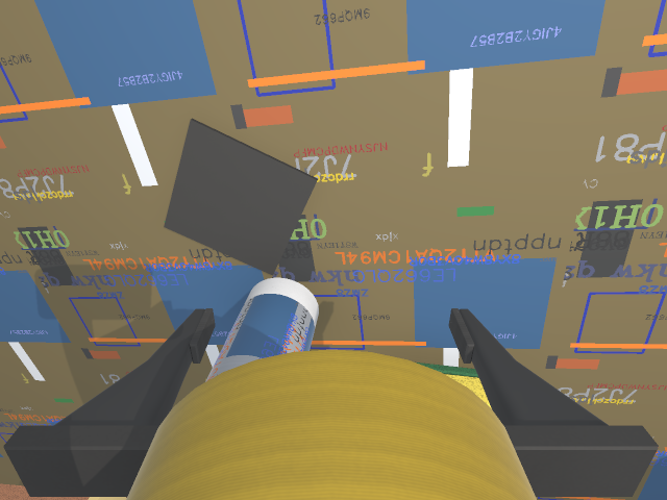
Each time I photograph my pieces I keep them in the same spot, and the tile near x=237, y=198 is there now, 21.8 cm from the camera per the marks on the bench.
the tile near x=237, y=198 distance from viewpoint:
21.8 cm
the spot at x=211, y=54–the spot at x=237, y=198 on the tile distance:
6.9 cm
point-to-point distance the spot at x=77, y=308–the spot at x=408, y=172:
24 cm
